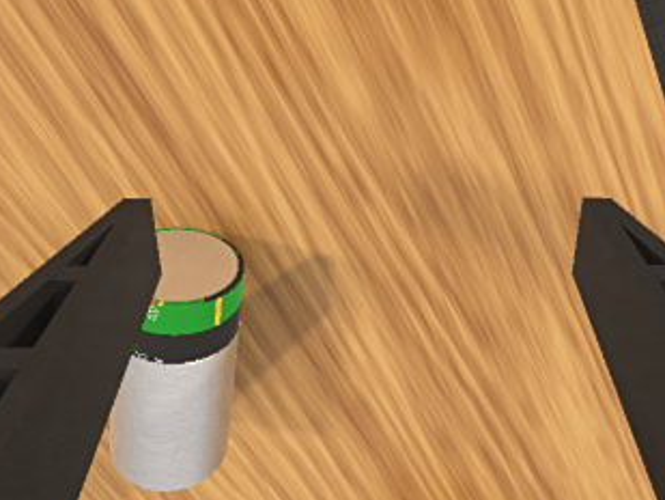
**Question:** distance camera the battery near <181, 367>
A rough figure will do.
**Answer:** 0.15 metres

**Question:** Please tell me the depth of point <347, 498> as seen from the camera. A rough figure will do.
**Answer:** 0.21 metres

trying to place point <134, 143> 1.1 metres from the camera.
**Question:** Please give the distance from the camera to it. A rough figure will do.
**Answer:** 0.15 metres

